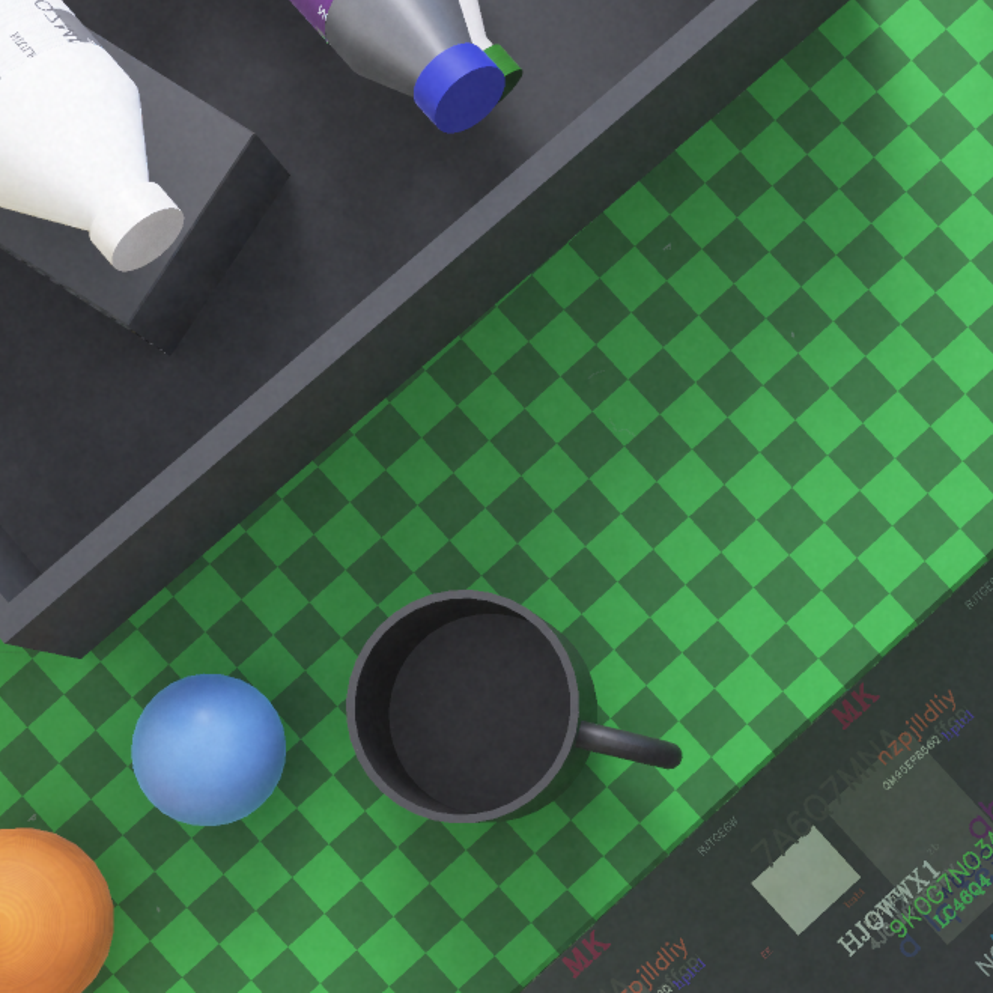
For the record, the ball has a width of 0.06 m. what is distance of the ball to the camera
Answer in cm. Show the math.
Physical span ≈ 6.0 cm (as stated)
Endpoints: (133, 750), (285, 750)
Span in pixels = 285 - 133 = 152 px
Focal length ≈ 3340 px
Depth = focal length * physical span / span in pixels = 3340 * 6.0 / 152 = 131.8 cm
